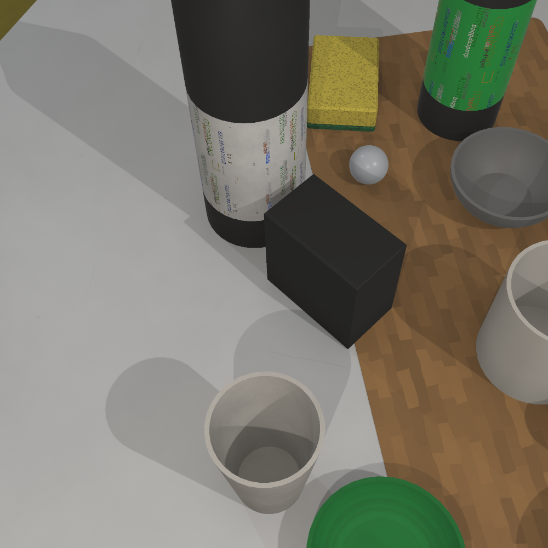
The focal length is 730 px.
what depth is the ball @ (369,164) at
63.6 cm
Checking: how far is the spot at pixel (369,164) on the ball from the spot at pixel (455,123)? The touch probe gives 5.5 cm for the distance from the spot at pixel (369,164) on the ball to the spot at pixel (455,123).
5.5 cm
